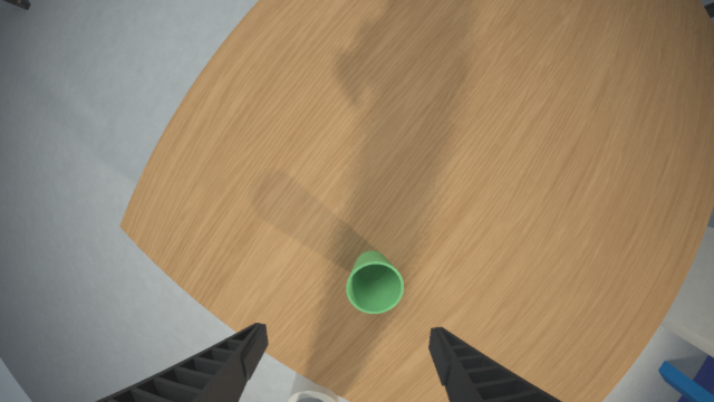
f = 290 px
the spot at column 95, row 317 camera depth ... 111.9 centimetres
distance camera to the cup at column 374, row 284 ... 38.9 centimetres
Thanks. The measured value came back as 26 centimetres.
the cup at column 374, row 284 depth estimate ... 26 centimetres
